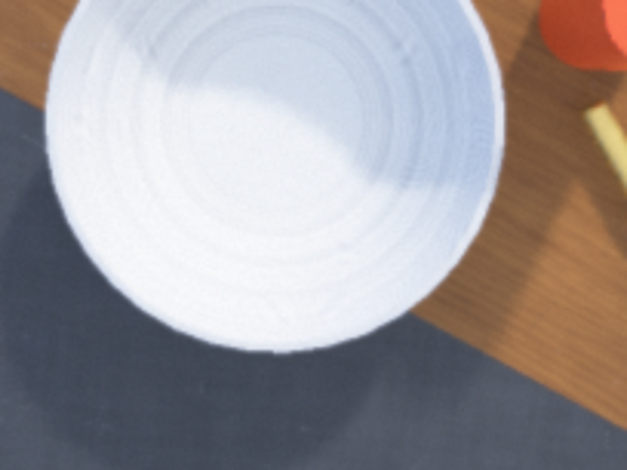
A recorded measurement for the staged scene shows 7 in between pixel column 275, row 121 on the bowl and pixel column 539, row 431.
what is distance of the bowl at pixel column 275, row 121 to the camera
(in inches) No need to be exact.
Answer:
15
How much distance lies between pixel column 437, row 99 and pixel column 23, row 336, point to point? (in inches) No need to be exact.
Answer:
8
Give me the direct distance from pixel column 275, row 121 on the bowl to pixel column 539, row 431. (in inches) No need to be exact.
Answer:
7
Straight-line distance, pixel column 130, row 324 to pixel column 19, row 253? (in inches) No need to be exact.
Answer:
2
